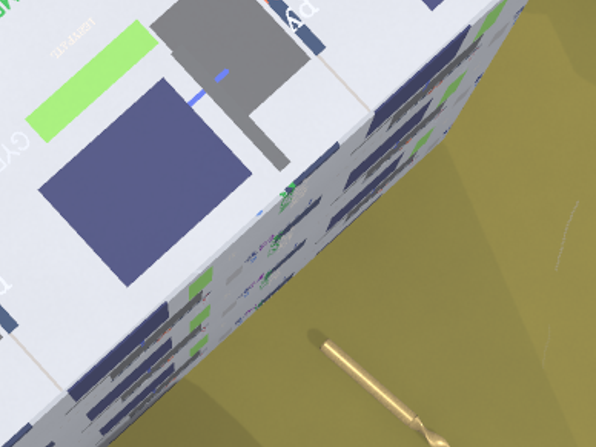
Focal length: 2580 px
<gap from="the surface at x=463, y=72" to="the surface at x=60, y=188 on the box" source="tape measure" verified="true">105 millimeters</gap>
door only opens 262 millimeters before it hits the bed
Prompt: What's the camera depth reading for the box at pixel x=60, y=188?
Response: The depth is 401 millimeters.

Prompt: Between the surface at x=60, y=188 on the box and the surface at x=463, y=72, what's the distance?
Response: 105 millimeters

